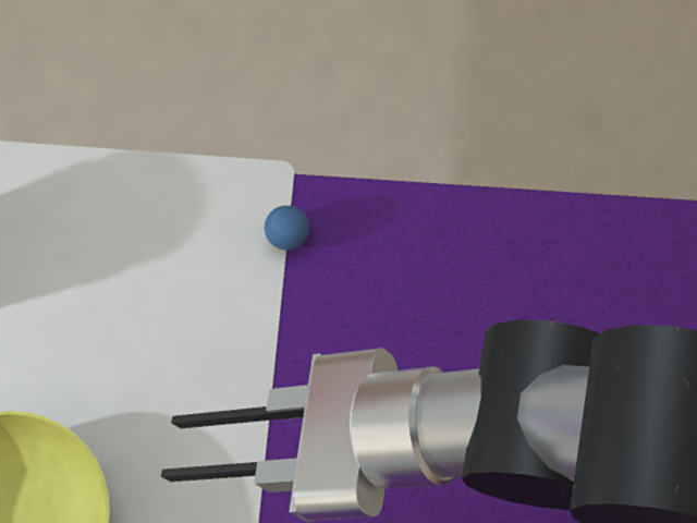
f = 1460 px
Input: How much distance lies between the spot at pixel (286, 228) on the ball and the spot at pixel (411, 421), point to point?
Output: It's about 41.2 centimeters.
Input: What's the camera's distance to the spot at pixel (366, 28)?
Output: Approximately 237.5 centimeters.
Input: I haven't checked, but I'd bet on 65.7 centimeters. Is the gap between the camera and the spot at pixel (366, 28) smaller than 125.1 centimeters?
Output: nope
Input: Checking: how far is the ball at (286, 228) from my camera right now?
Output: Its depth is about 126.8 centimeters.
